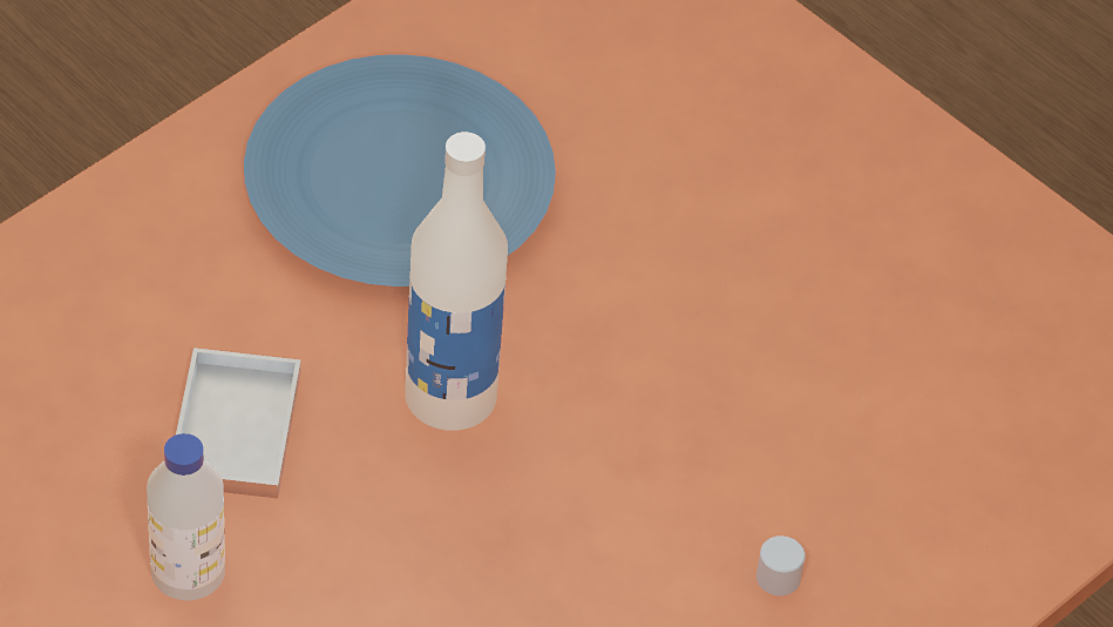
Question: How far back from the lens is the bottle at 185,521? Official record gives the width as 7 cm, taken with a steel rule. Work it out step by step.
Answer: True size = 7.0 cm (from the question)
Edges: (148, 517), (223, 515)
Size in pixels = √((223 - 148)² + (517 - 515)²) = 75 px
Focal length ≈ 3580 px
Distance = focal length × true size / size in pixels = 3580 × 7.0 / 75 = 334.1 cm
